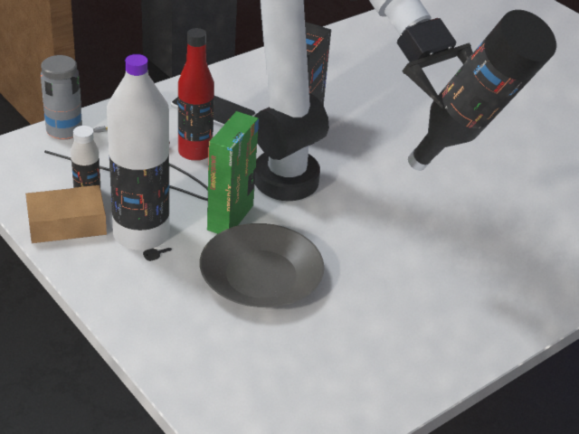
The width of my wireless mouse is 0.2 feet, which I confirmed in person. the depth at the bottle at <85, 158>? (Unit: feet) Roughly 5.4 feet
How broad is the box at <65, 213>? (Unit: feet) Roughly 0.4 feet
